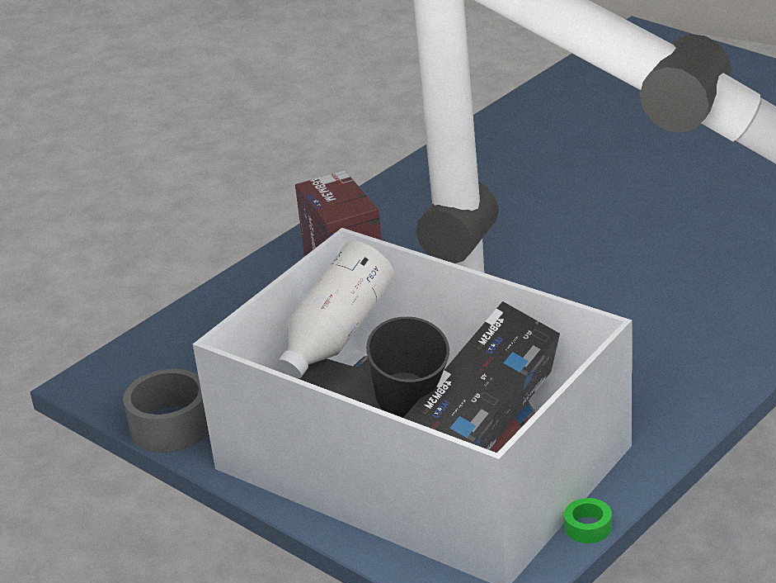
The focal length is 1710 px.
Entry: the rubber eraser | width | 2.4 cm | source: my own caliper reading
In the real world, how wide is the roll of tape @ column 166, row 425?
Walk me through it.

Depth ≈ 189.9 cm
Endpoints: (127, 418), (203, 404)
Span in the image = √((203 - 127)² + (418 - 404)²) = 77 px
Actual span = depth · span in the image / focal length = 189.9 · 77 / 1710 = 8.6 cm
